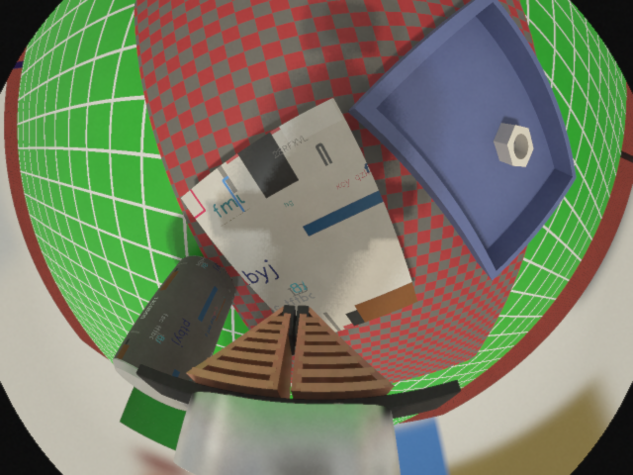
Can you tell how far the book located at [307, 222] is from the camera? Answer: 5 inches
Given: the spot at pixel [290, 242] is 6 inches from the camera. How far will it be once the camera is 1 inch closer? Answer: 5 inches
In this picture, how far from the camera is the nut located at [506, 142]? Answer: 4 inches
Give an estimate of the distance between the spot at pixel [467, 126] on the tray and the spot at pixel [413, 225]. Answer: 4 inches
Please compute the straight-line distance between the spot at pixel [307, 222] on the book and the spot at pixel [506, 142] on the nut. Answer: 7 inches
